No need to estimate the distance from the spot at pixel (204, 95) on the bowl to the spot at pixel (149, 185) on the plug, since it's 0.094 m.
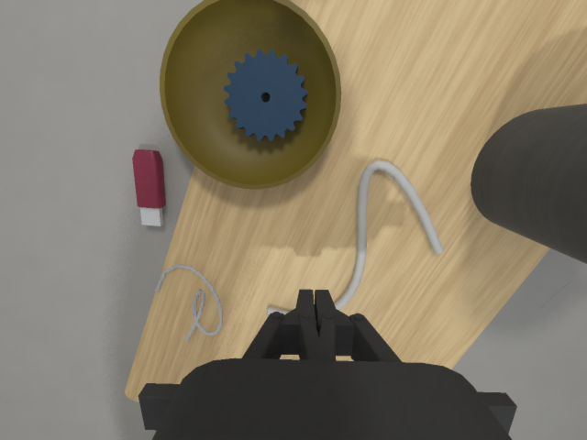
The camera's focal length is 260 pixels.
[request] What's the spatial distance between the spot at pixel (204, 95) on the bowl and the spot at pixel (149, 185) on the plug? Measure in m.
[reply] 0.094
